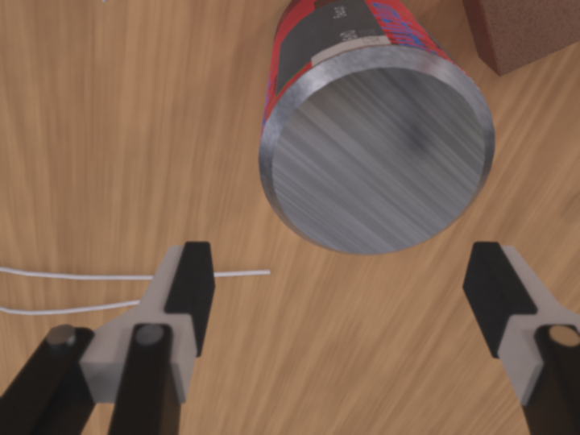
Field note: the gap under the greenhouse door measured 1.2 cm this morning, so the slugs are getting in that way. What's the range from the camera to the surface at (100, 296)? 32.8 cm.
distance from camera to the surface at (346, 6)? 15.6 cm.
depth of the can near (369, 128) 12.4 cm.
